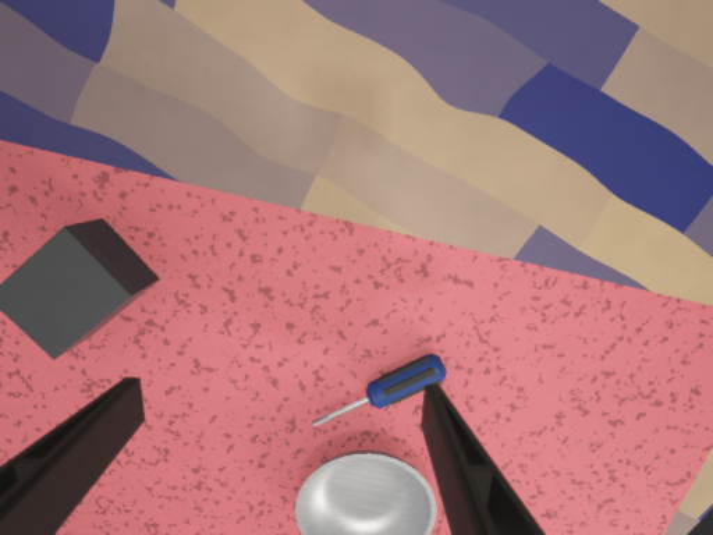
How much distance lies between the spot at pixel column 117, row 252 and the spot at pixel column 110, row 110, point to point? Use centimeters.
6.7

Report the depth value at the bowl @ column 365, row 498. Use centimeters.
23.3

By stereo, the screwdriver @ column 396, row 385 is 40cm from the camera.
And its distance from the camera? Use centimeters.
40

